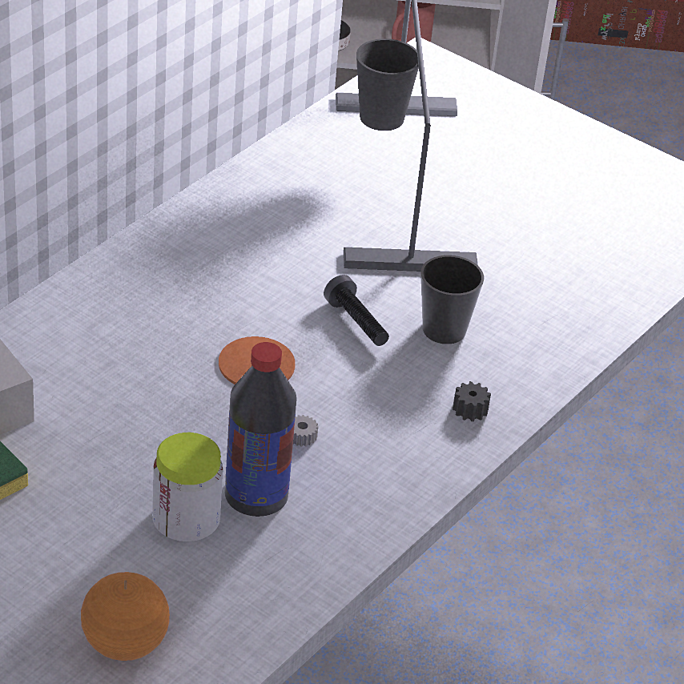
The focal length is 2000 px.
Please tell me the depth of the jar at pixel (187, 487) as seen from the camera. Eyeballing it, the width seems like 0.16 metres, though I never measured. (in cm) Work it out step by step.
Actual size ≈ 6.8 cm
Opposite edges: (153, 486), (221, 487)
Apparent size = √((221 - 153)² + (487 - 486)²) = 68 px
Depth = focal length × actual size / apparent size = 2000 × 6.8 / 68 = 200.0 cm
